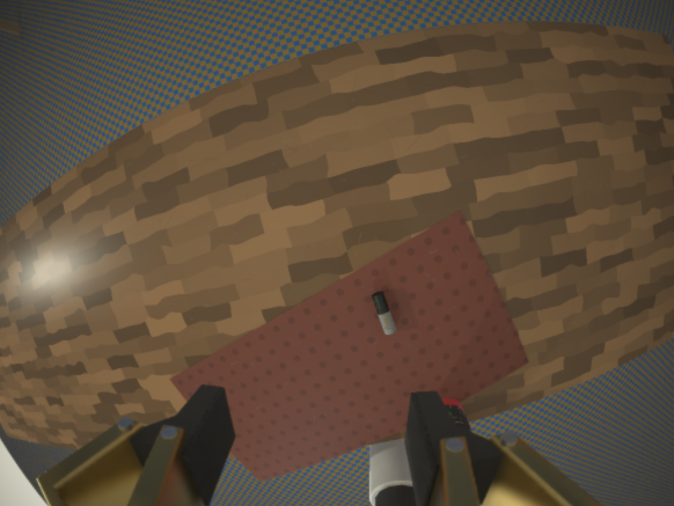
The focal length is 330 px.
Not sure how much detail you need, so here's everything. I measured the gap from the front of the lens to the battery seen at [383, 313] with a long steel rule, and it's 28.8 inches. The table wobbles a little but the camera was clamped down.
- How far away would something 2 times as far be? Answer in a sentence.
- It works out to 57.6 inches.
